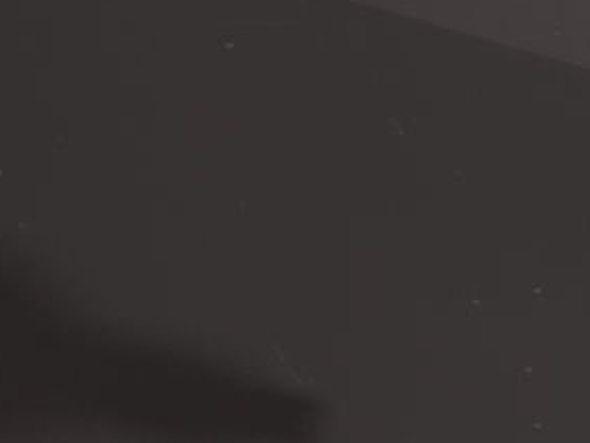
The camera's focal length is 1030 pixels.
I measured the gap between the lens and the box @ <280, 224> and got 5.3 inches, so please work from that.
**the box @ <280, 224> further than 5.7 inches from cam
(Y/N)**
N

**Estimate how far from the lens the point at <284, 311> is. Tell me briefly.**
The range from the camera to the point at <284, 311> is 5.6 inches.

